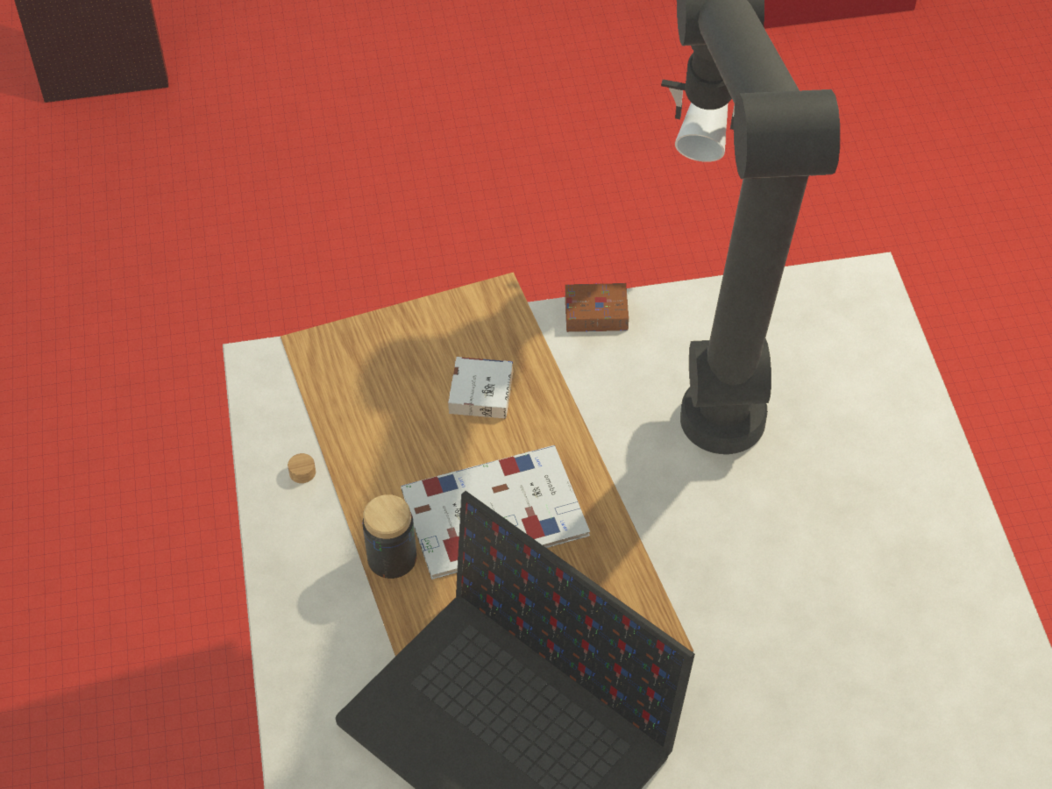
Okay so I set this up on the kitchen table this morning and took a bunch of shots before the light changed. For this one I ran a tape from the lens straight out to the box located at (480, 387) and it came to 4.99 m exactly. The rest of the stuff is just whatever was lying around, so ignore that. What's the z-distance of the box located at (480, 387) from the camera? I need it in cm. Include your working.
Distance = 499.0 cm (from the question)
So the depth is 499.0 cm.
